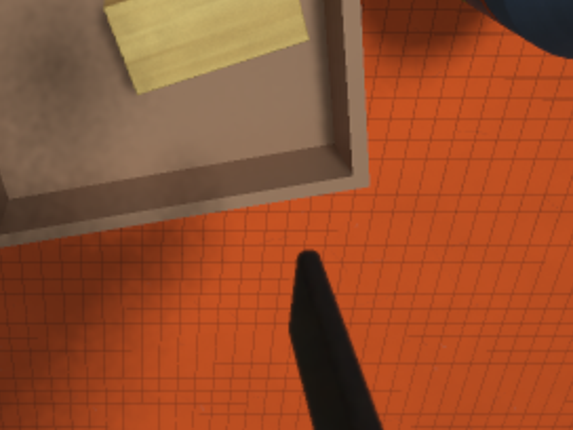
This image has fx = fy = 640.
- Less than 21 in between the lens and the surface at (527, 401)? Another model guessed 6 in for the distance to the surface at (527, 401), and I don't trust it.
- yep
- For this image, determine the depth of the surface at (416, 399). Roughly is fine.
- 15 in
